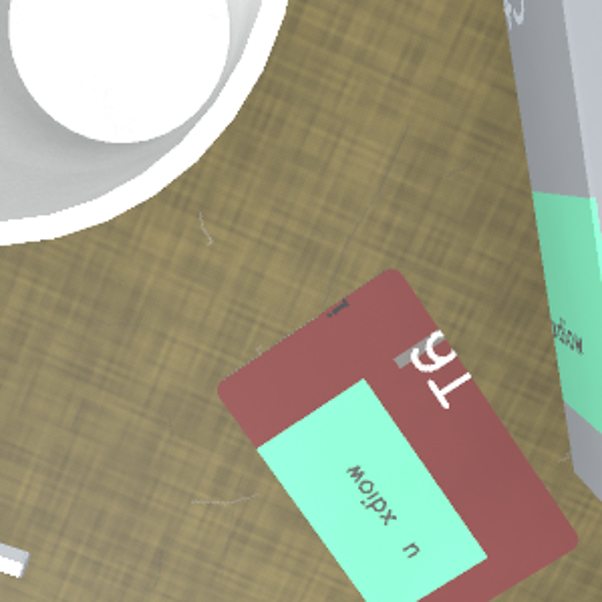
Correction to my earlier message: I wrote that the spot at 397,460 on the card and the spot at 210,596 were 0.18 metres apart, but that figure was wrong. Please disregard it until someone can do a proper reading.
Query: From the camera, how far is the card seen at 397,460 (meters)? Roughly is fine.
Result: 0.21
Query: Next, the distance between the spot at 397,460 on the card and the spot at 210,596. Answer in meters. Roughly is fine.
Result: 0.06
